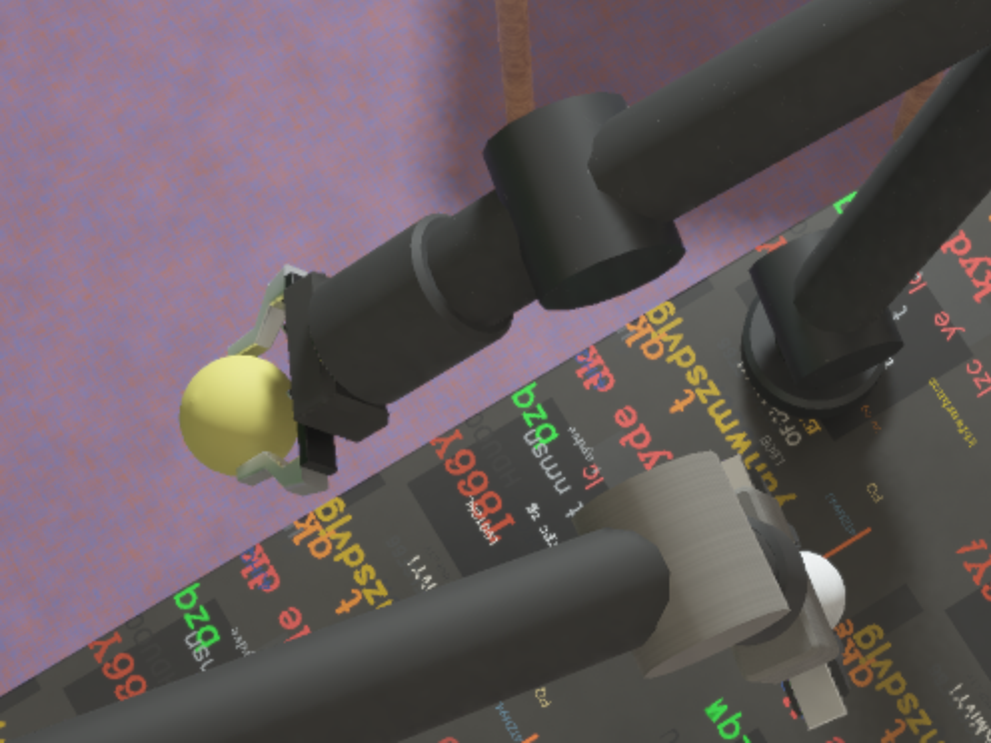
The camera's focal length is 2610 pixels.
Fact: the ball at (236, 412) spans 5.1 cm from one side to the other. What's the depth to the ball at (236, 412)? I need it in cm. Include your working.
True size: about 5.1 cm, as given
Edges: (181, 422), (292, 407)
Size in the image = sqrt((292 - 181)^2 + (422 - 407)^2) = 112 px
Distance from the camera = focal length * true size / size in the image = 2610 * 5.1 / 112 = 118.8 cm
